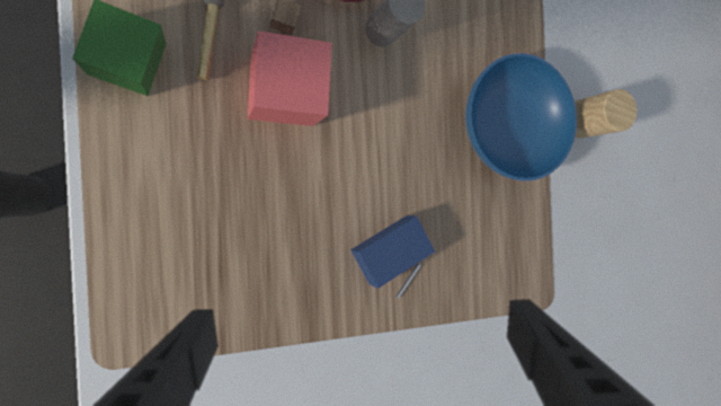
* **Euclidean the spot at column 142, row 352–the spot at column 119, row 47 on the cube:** 23.5 centimeters.
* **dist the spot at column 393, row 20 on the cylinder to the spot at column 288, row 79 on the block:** 10.3 centimeters.
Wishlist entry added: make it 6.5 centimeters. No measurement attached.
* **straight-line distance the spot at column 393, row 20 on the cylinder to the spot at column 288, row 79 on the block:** 10.3 centimeters.
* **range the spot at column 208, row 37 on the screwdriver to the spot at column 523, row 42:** 31.3 centimeters.
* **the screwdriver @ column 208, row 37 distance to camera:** 39.1 centimeters.
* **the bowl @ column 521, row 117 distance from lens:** 49.3 centimeters.
